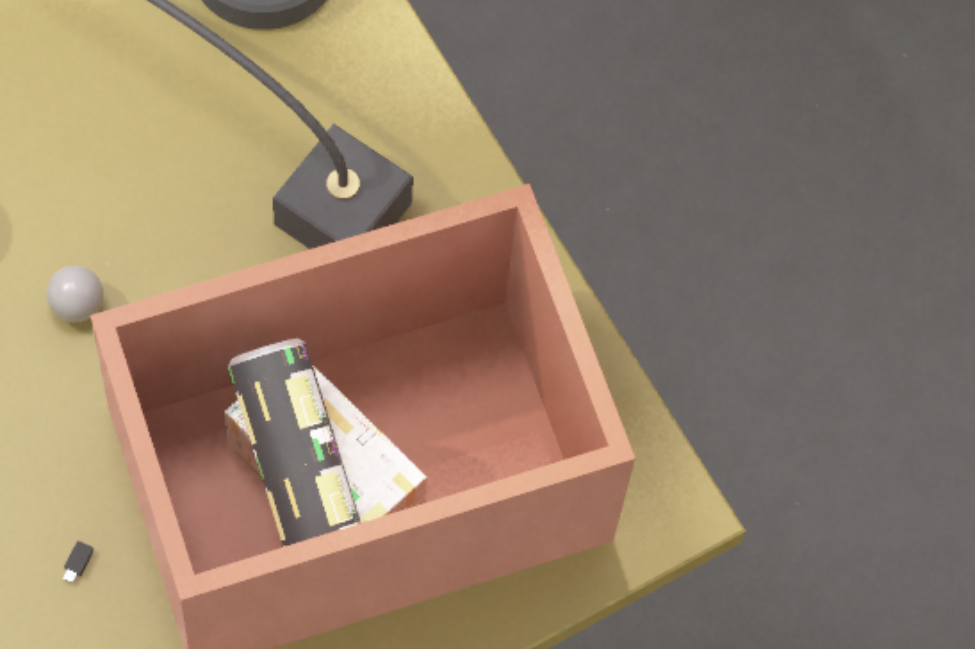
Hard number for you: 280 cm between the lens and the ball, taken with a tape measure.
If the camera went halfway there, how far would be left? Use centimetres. 140
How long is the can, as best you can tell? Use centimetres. 16
